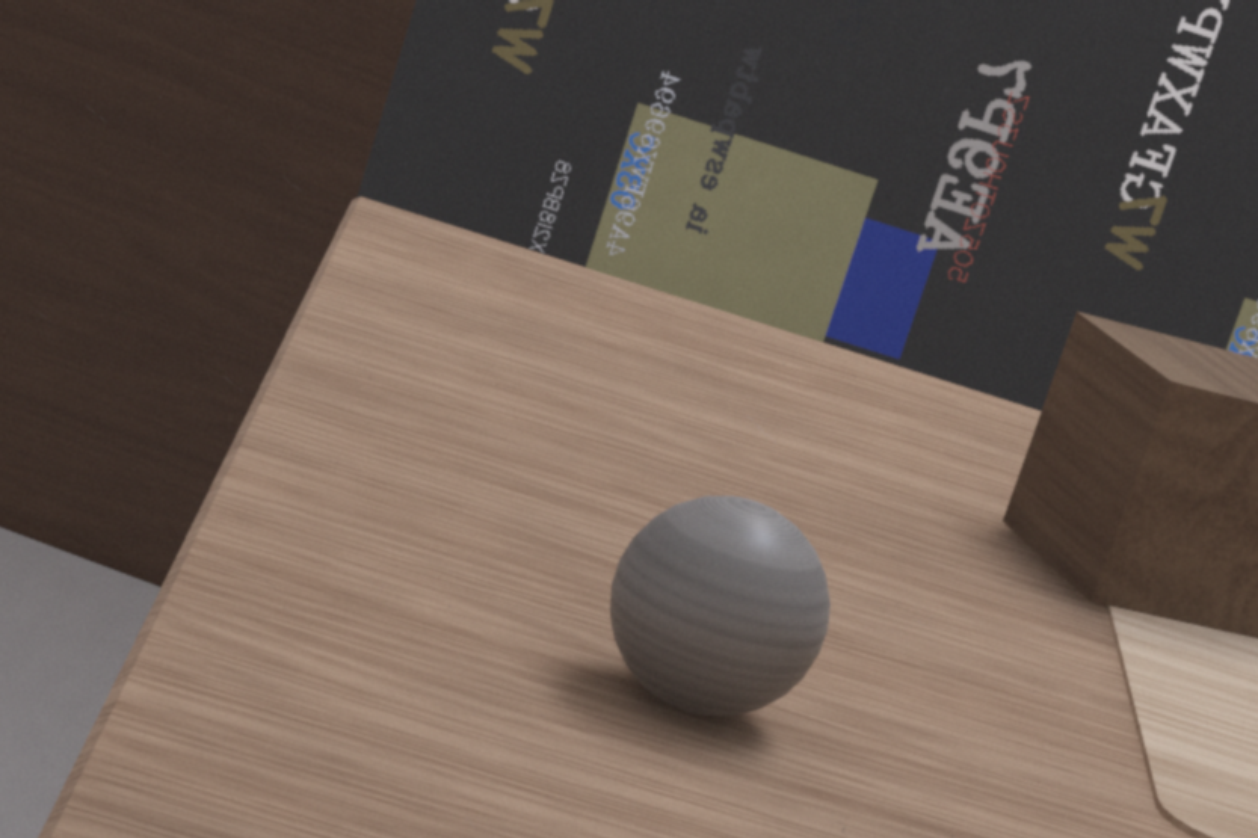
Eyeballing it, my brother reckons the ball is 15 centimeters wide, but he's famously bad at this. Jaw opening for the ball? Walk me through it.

Distance from the camera: about 64.4 cm
Endpoints: (610, 606), (829, 606)
Apparent size = 829 - 610 = 219 px
Focal length: about 3620 px
Physical size = distance from the camera * apparent size / focal length = 64.4 * 219 / 3620 = 3.9 cm
